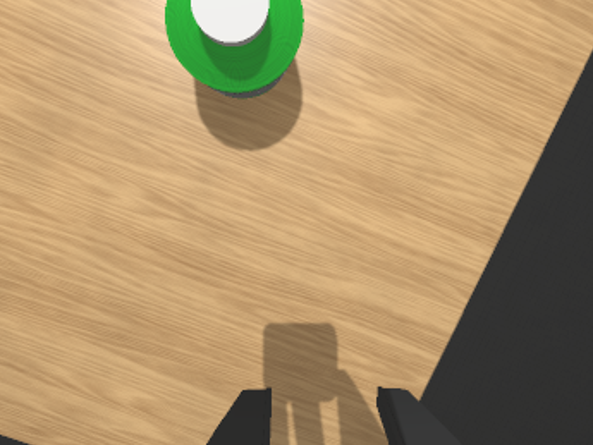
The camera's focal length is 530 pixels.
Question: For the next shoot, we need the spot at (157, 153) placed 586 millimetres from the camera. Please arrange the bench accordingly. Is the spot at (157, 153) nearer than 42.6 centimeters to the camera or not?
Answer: Yes

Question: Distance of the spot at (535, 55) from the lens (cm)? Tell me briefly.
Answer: 34.9 centimeters, roughly.

